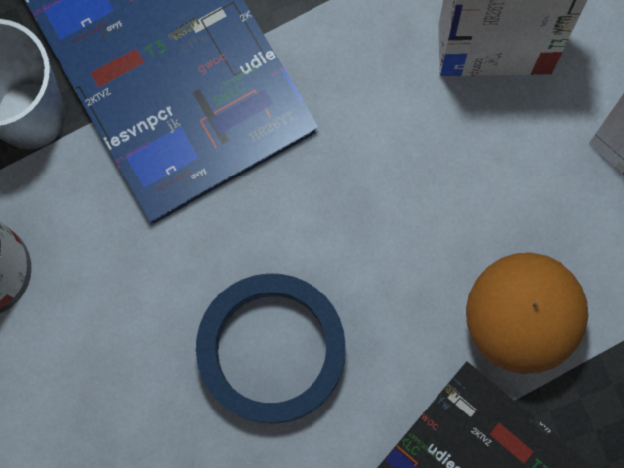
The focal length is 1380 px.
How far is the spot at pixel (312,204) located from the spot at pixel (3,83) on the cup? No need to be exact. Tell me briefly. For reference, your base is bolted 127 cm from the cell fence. roughly 24 cm
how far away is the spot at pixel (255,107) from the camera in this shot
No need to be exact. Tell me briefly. Looks like 99 cm.
